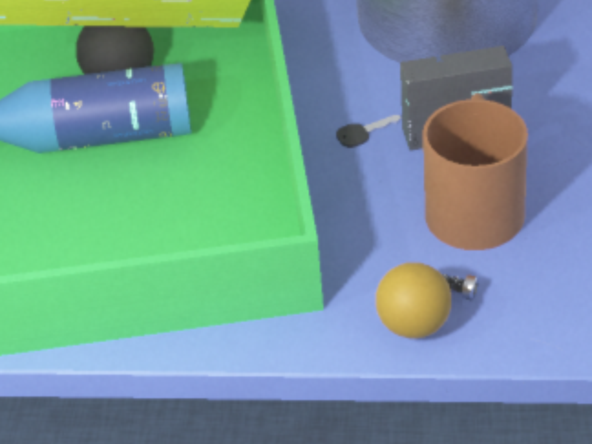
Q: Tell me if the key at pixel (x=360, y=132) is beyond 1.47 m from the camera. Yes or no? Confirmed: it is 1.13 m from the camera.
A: No.
